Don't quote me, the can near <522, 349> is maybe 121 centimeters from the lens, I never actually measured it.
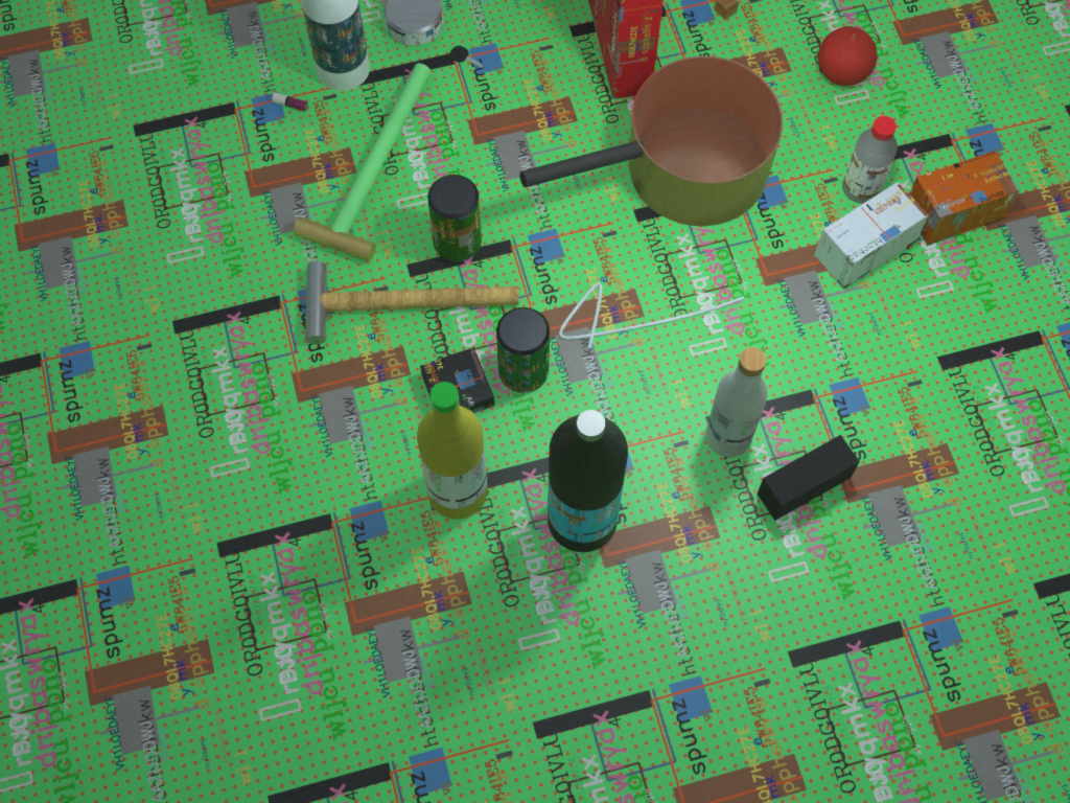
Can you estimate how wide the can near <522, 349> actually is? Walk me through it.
Depth ≈ 183.7 cm
Edges: (497, 350), (549, 350)
Span in pixels = 549 - 497 = 52 px
Focal length ≈ 1490 px
Real span = depth · span in pixels / focal length = 183.7 · 52 / 1490 = 6.4 cm
